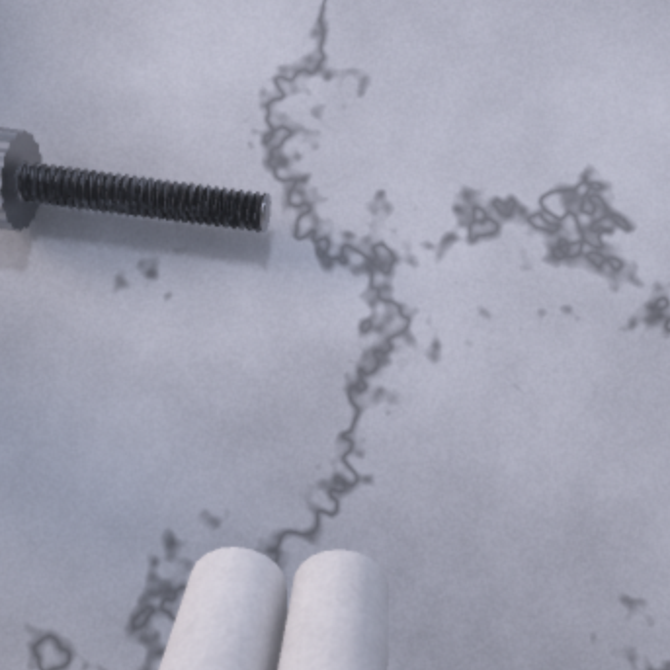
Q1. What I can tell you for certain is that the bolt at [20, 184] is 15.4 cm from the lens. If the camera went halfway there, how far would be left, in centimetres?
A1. 7.7

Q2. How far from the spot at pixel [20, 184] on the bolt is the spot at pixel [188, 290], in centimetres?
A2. 3.2

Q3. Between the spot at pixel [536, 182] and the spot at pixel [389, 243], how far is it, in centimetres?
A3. 2.9

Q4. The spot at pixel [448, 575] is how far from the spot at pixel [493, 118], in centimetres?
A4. 8.3

